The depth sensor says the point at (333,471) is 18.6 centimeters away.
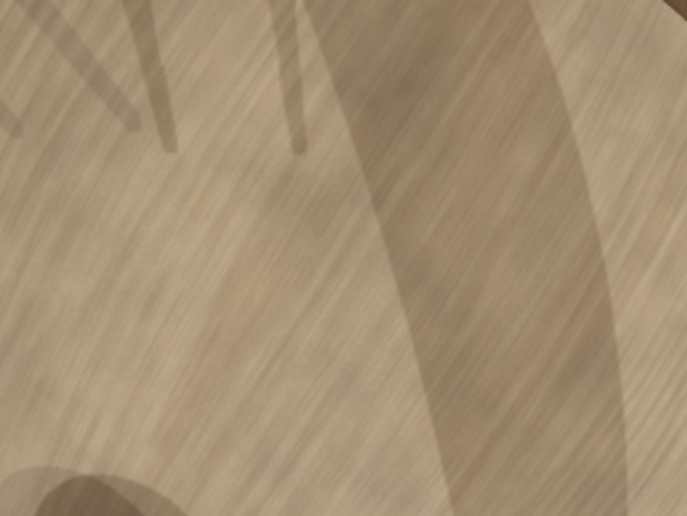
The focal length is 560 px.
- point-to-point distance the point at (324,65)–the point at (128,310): 10.6 centimeters.
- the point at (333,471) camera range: 18.6 centimeters.
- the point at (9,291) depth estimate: 18.1 centimeters.
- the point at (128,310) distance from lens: 18.2 centimeters.
